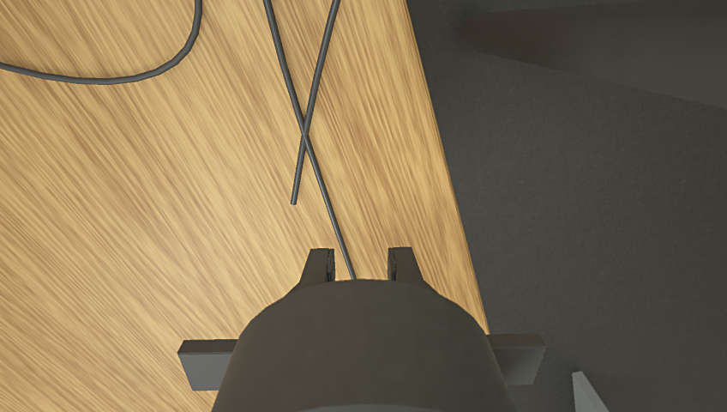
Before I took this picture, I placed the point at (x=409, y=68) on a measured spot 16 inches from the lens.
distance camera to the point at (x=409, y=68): 16 inches
